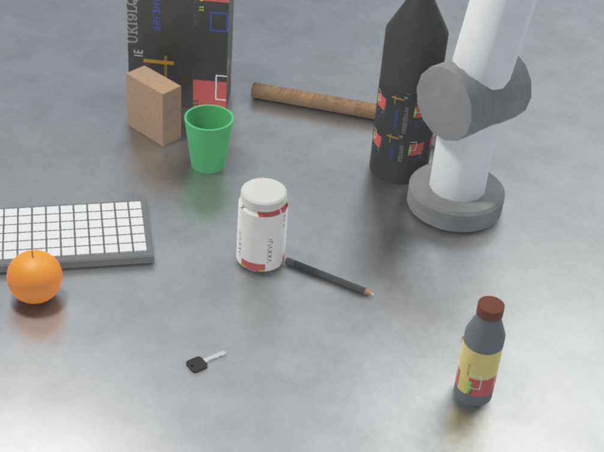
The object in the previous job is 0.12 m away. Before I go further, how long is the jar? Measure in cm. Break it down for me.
Depth ≈ 151.4 cm
Endpoints: (260, 271), (264, 178)
Span in pixels = √((264 - 260)² + (271 - 178)²) = 93 px
Focal length ≈ 1160 px
Physical span = depth × span in pixels / focal length = 151.4 × 93 / 1160 = 12.1 cm
